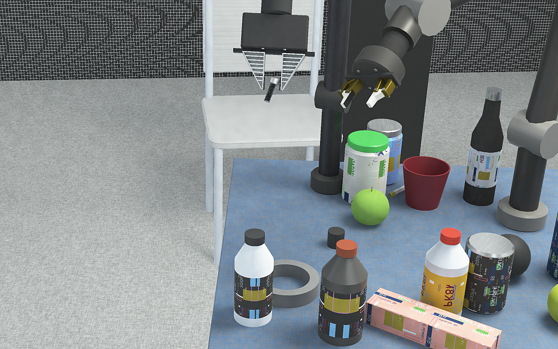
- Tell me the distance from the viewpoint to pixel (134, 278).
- Around 277 centimetres
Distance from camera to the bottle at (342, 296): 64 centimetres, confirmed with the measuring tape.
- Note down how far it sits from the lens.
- 64 centimetres
